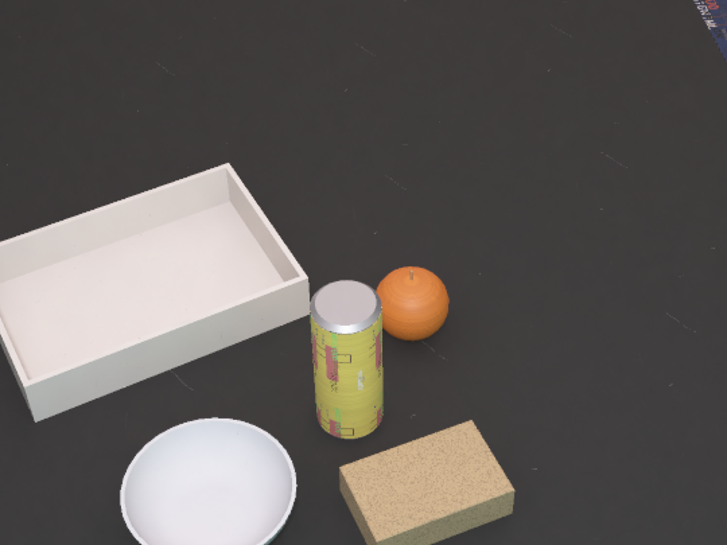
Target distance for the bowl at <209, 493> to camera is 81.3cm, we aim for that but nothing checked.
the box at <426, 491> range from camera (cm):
97.7
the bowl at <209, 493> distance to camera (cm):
101.2
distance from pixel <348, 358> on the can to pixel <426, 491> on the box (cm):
11.4
